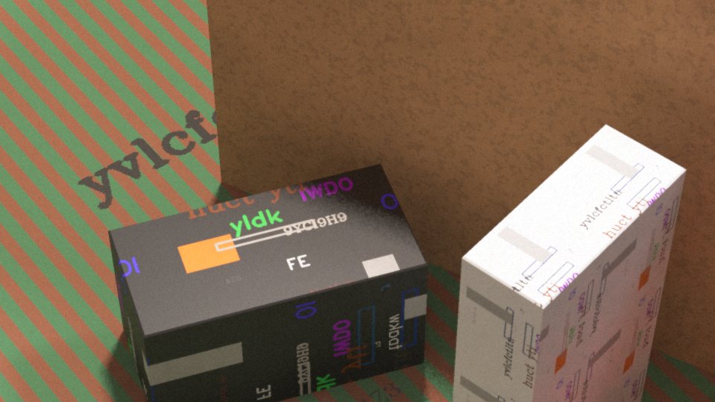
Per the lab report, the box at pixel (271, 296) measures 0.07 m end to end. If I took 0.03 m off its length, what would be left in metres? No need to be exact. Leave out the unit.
0.04
